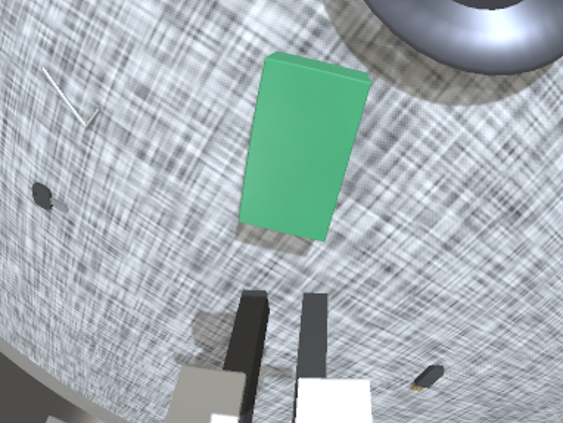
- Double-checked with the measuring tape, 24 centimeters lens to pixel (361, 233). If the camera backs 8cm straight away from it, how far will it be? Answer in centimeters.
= 32
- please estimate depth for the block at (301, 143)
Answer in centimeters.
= 17.7
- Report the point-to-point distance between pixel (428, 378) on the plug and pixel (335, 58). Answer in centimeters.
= 31.7
